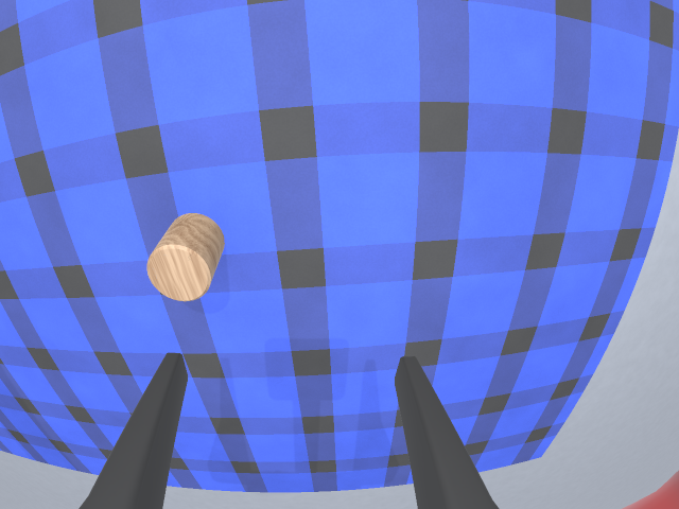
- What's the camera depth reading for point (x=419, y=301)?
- 176 millimeters.
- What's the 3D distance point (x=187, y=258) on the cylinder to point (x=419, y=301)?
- 107 millimeters.
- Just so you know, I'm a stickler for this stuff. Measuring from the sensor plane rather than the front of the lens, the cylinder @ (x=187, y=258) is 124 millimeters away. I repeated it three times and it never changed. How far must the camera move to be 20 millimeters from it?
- 104 millimeters.
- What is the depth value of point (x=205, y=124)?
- 128 millimeters.
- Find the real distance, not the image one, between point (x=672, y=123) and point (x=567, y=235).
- 88 millimeters.
